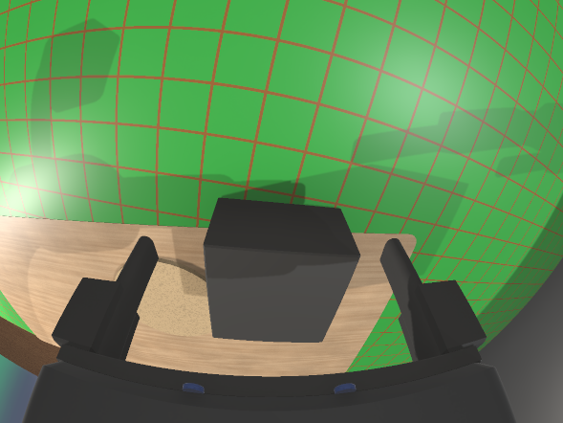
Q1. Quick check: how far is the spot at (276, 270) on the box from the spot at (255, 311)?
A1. 0.034 m

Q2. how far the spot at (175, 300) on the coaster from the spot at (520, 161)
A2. 0.296 m

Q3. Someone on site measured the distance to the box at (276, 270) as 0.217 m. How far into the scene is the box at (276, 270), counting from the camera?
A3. 0.217 m

